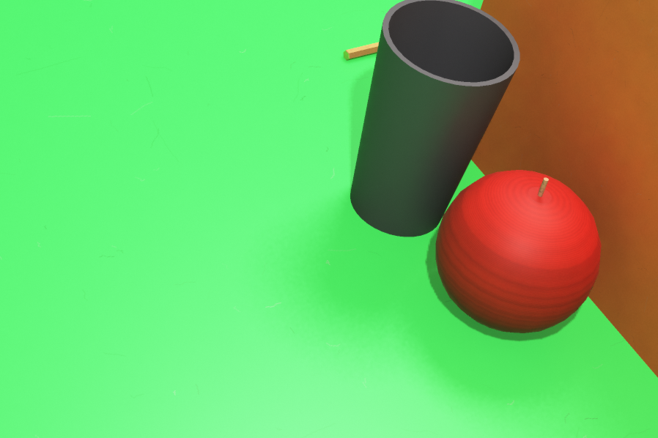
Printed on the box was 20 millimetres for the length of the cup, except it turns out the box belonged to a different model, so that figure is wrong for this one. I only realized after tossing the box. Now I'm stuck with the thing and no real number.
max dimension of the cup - 122 millimetres
